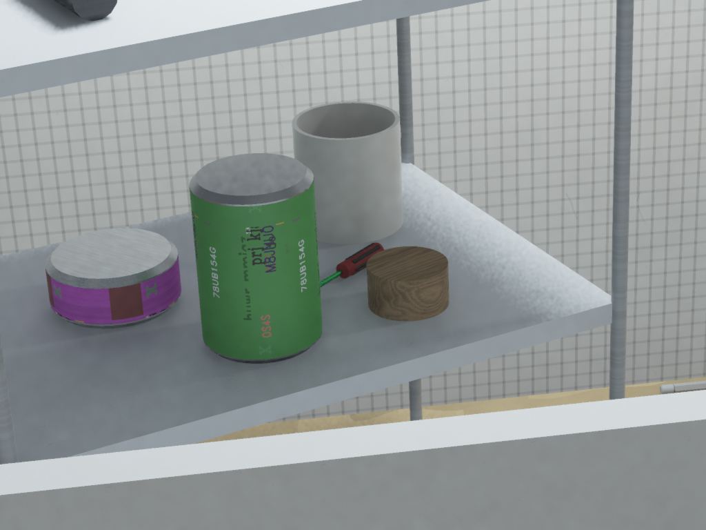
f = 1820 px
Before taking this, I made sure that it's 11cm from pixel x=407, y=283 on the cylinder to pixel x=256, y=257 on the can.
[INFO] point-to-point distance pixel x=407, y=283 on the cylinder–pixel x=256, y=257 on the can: 11cm
